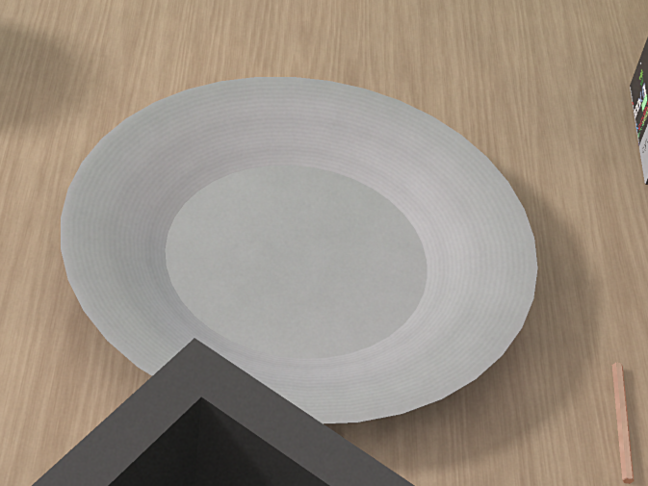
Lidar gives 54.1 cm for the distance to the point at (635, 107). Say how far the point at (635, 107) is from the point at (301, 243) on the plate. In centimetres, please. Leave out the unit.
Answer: 16.8
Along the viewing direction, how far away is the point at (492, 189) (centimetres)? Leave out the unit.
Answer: 47.7
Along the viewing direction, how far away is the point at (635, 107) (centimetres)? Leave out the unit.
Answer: 54.1
